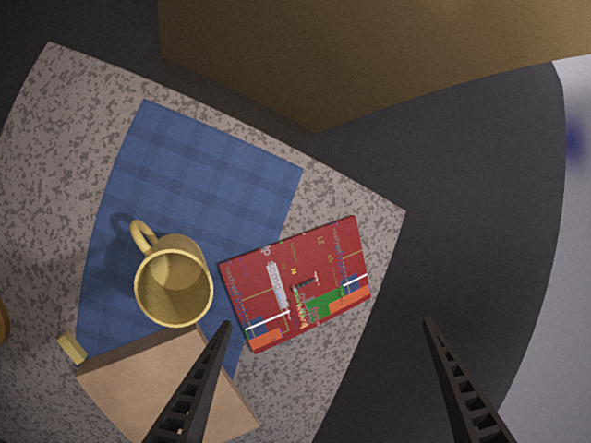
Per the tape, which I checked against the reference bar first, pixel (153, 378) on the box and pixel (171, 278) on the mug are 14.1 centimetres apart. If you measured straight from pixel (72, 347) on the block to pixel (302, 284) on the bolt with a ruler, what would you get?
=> Straight line: 35.4 centimetres.
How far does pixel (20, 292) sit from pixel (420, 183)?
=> It comes to 155.3 centimetres.
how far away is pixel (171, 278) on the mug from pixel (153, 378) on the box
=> It comes to 14.1 centimetres.
